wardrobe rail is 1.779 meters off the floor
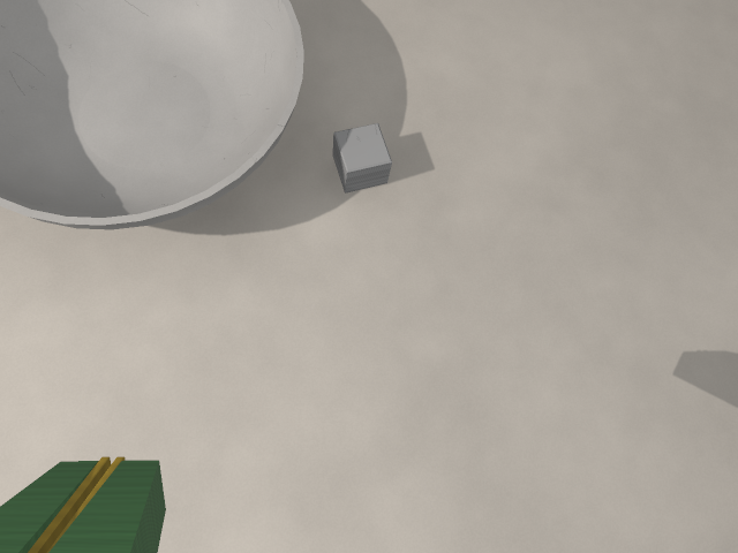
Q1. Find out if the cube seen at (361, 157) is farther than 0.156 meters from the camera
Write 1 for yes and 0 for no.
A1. 1

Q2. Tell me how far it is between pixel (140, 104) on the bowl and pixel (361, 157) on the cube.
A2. Around 0.112 meters

